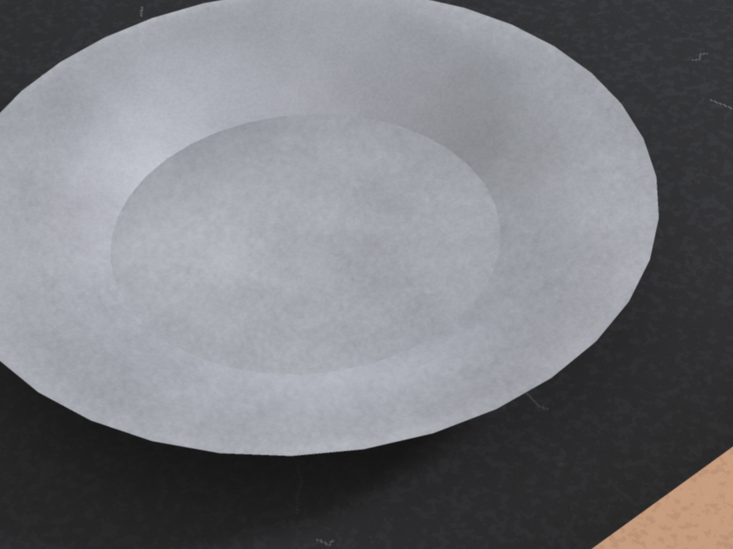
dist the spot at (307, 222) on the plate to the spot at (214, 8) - 0.077 m
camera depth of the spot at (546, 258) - 0.399 m
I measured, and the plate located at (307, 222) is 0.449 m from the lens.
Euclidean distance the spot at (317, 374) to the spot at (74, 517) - 0.066 m
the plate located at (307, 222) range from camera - 0.449 m
